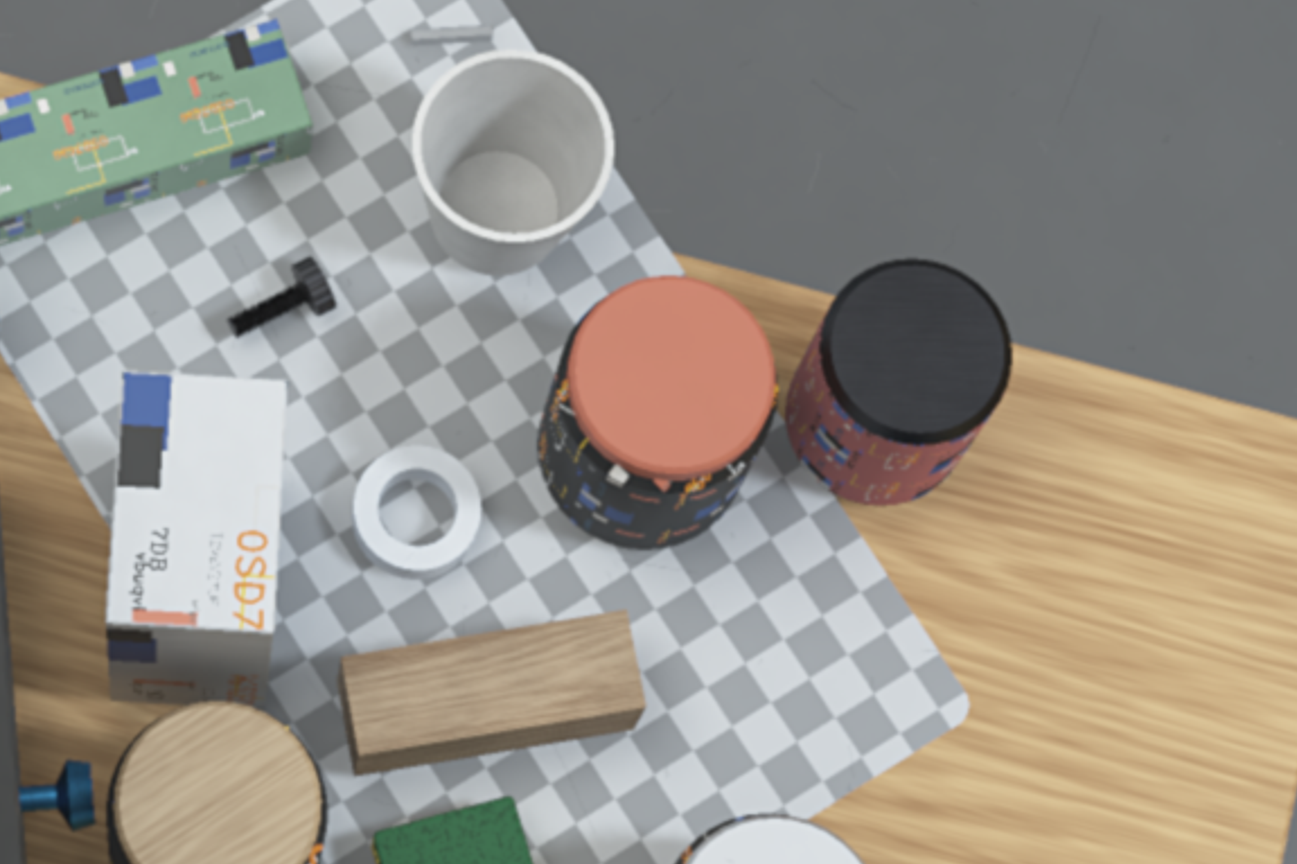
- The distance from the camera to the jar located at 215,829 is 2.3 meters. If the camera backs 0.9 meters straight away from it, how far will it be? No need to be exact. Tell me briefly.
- That would be 3.2 meters.
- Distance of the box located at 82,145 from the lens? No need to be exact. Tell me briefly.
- Depth: 2.5 meters.
